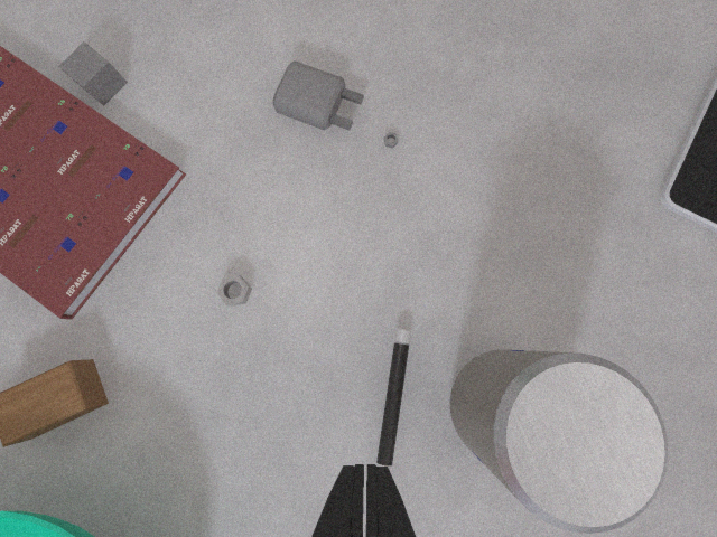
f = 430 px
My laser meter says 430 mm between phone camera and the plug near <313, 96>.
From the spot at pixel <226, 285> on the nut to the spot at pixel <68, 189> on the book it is 187 mm.
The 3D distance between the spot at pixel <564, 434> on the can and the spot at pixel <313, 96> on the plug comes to 361 mm.
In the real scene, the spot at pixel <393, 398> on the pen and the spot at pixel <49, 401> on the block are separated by 301 mm, point to point.
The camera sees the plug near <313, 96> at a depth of 430 mm.
